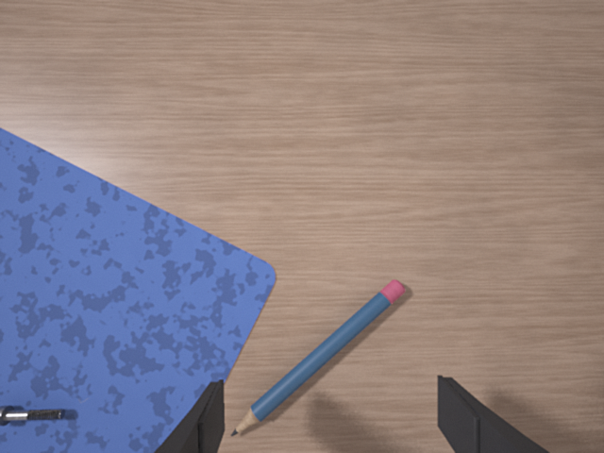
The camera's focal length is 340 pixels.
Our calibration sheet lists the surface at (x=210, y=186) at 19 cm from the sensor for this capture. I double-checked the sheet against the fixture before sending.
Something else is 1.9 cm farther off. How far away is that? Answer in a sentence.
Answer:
Going by the figure you gave, it's 20.9 cm.
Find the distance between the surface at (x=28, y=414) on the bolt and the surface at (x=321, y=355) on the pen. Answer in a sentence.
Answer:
The 3D distance between the surface at (x=28, y=414) on the bolt and the surface at (x=321, y=355) on the pen comes to 14 cm.
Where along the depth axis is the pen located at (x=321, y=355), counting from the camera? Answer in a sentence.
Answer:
The camera sees the pen located at (x=321, y=355) at a depth of 16.9 cm.
